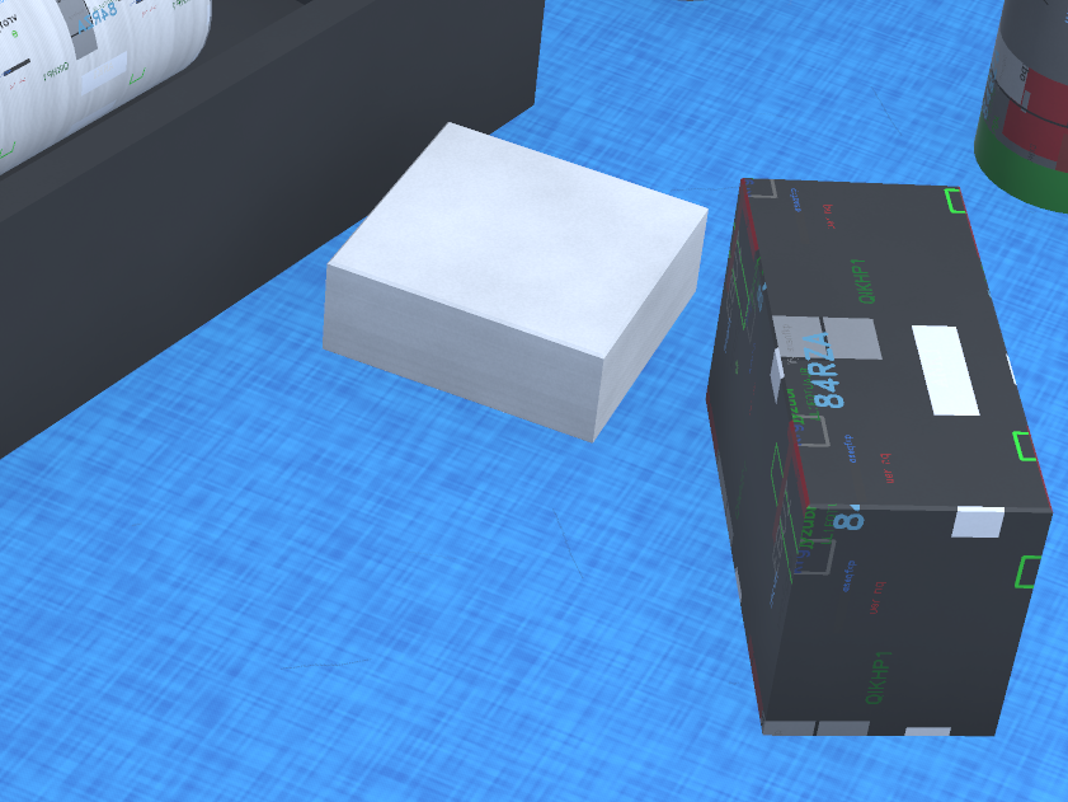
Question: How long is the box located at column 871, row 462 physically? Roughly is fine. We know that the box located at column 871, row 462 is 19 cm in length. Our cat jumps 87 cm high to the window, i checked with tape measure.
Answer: 19 cm

